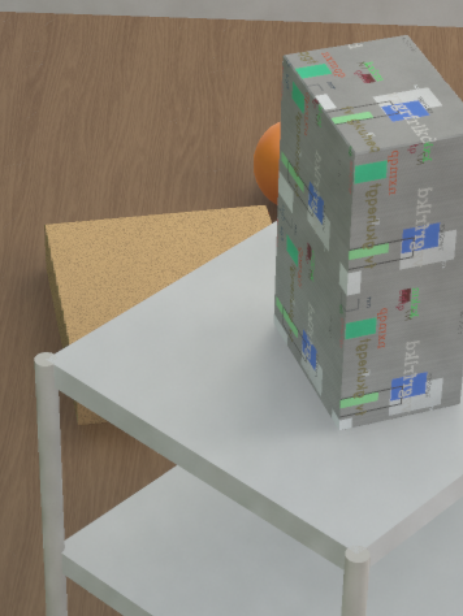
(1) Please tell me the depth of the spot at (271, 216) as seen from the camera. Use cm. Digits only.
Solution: 179.3
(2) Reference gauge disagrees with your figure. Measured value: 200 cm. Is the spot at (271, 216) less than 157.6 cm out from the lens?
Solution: nope
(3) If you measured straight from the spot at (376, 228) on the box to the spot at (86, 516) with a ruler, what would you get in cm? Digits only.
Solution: 55.6
